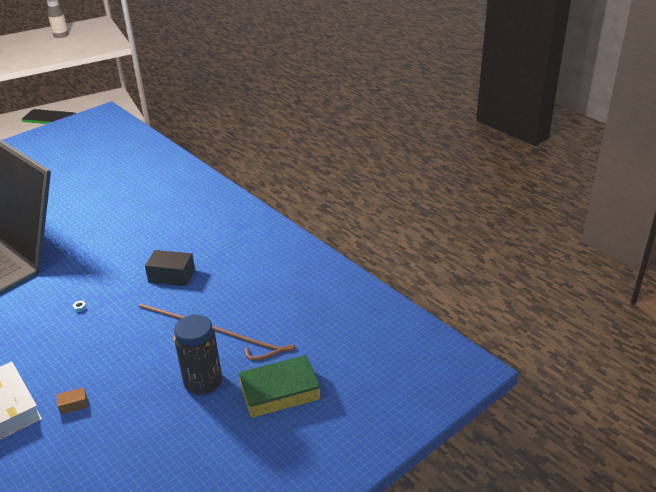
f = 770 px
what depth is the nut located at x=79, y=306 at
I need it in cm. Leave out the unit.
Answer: 137.7
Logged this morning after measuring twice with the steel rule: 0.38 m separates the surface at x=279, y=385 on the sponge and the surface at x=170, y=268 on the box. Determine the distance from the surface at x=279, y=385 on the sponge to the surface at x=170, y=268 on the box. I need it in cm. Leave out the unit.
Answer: 38
